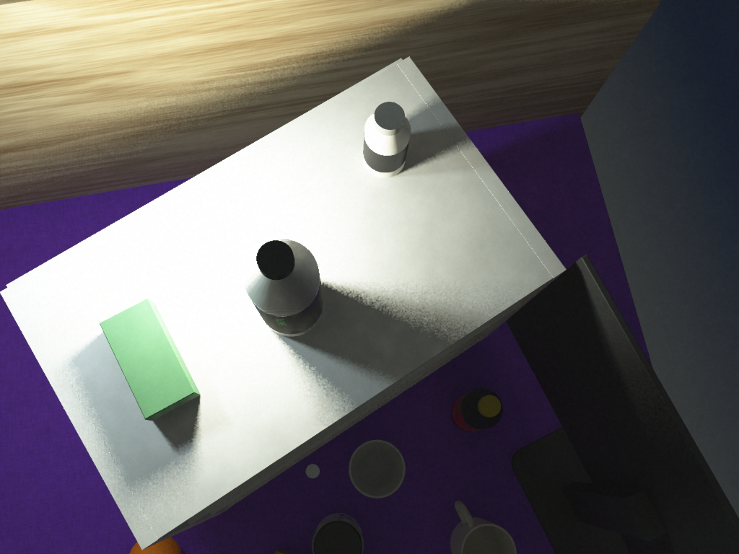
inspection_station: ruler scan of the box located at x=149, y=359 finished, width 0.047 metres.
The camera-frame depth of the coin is 0.946 metres.
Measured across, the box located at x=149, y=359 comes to 0.047 metres.
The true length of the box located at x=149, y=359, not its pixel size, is 0.093 metres.
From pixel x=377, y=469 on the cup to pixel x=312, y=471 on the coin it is 0.085 metres.
